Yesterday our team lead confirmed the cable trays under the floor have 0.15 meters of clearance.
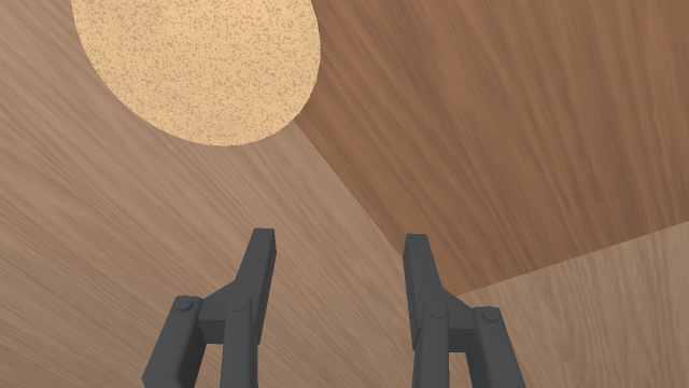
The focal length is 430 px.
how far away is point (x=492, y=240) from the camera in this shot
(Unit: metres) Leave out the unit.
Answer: 0.242
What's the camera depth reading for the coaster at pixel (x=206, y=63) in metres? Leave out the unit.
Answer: 0.178
